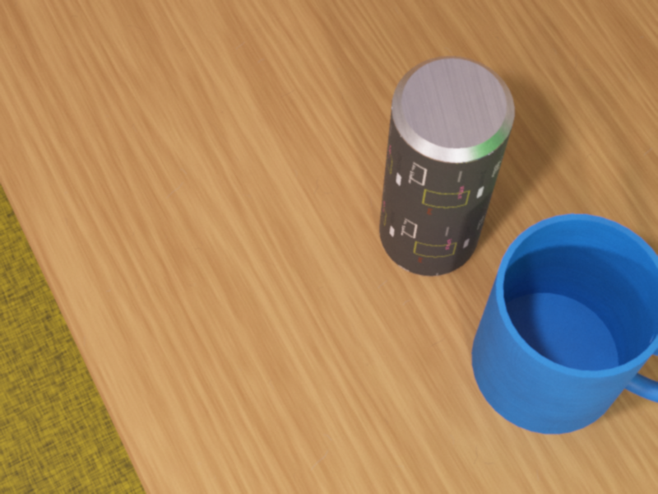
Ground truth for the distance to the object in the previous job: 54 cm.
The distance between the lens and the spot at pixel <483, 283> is 60.5 cm.
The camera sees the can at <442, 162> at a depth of 48.8 cm.
